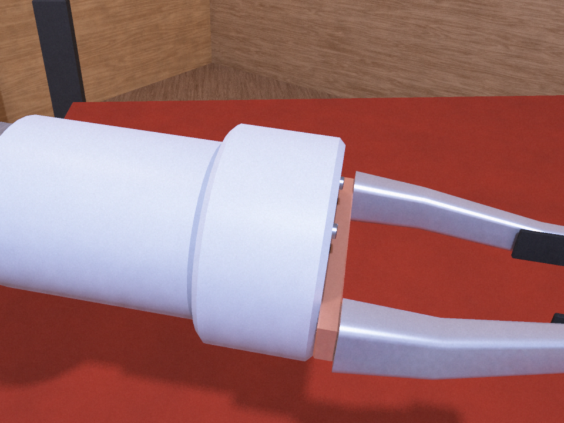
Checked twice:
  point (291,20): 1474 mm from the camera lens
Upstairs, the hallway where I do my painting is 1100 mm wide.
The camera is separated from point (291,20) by 1474 mm.
